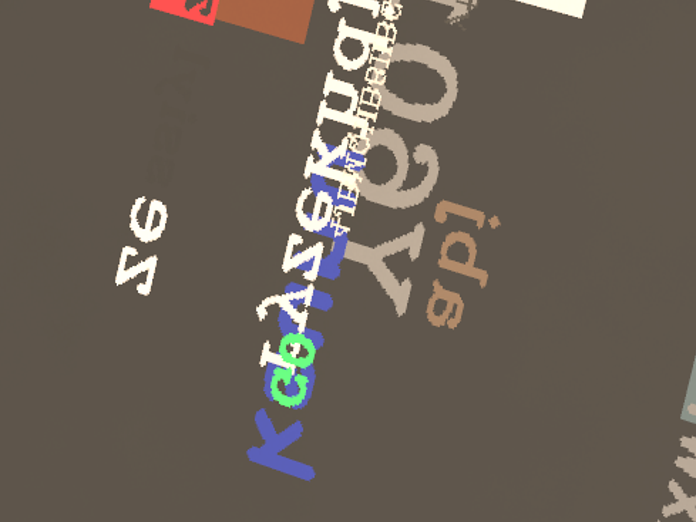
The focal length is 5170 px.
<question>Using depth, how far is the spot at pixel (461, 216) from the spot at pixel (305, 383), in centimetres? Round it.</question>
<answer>6 centimeters</answer>
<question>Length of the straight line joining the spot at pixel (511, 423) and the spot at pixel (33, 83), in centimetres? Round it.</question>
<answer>17 centimeters</answer>
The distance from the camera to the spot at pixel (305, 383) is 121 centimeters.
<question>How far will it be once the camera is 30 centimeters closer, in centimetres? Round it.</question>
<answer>91 centimeters</answer>
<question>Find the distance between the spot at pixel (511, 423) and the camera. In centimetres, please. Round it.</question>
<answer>117 centimeters</answer>
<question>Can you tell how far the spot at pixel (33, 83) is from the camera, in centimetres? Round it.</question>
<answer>126 centimeters</answer>
